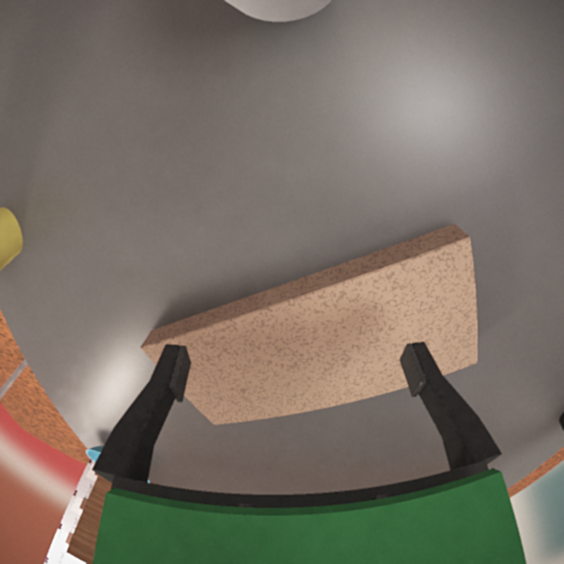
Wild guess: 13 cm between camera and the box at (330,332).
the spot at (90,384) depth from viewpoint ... 27 cm
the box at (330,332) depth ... 16 cm
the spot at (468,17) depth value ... 8 cm
